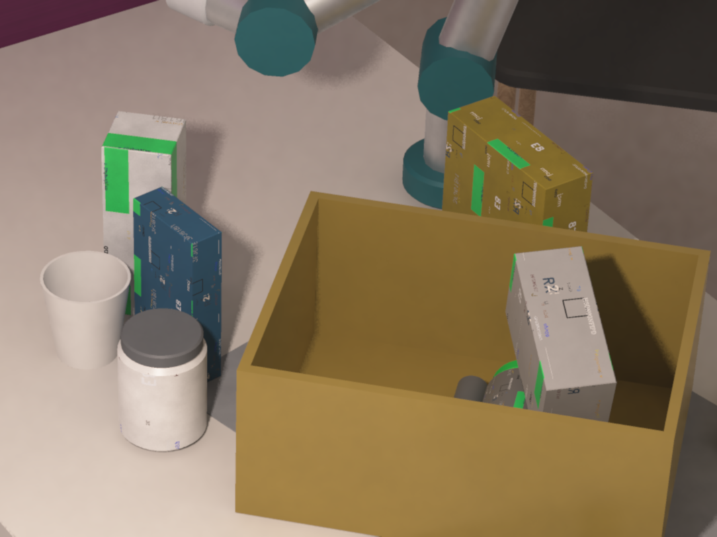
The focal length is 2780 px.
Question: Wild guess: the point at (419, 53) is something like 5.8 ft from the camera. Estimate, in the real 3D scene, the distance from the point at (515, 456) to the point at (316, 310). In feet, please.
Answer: 1.3 ft

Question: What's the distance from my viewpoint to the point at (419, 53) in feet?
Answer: 16.2 ft

